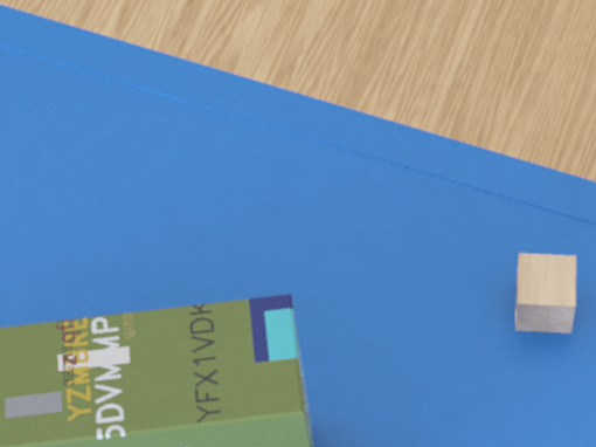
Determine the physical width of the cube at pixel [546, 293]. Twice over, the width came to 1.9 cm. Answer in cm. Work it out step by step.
Actual span = 1.9 cm, as given
Answer: 1.9 cm
